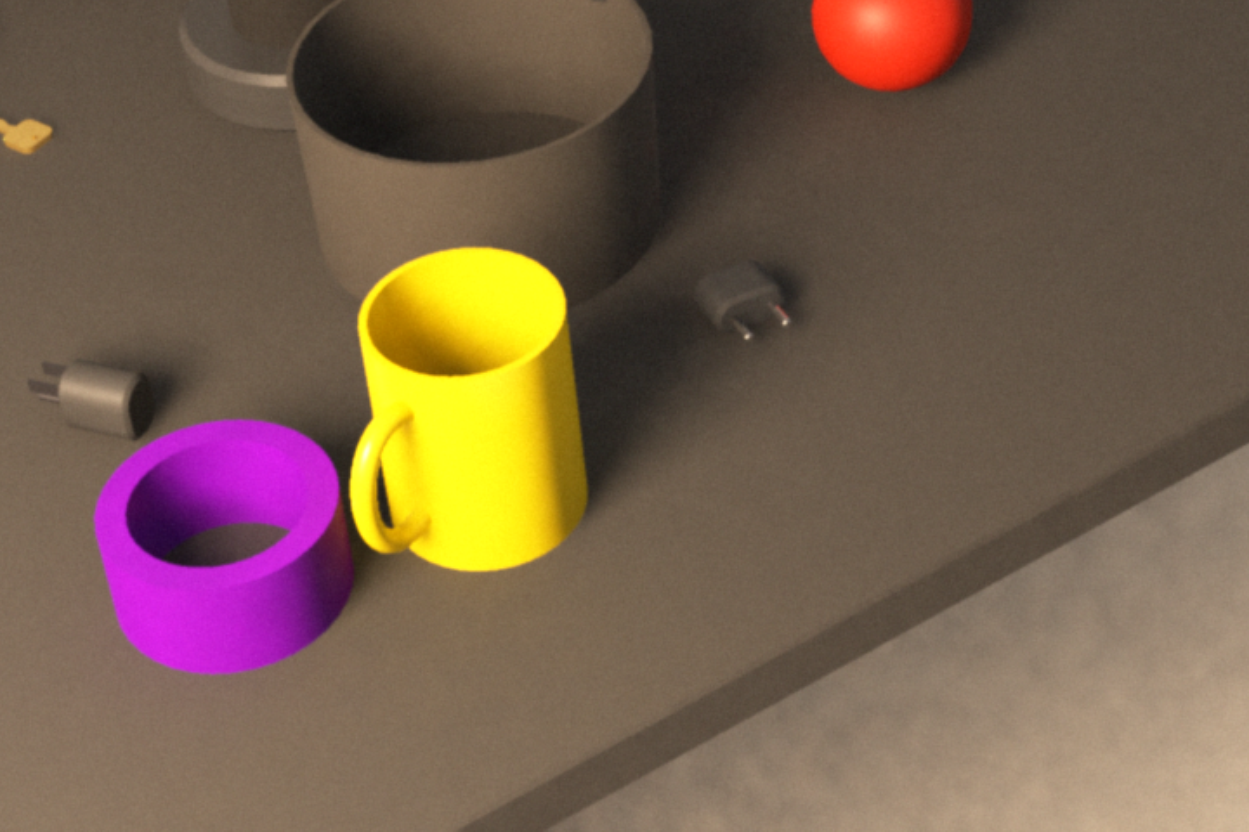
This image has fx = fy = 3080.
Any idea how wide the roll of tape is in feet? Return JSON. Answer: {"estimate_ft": 0.3}
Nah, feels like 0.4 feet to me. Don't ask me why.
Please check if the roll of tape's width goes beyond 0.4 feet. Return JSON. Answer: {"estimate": false}
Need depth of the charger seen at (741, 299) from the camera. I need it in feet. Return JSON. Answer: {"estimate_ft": 4.5}
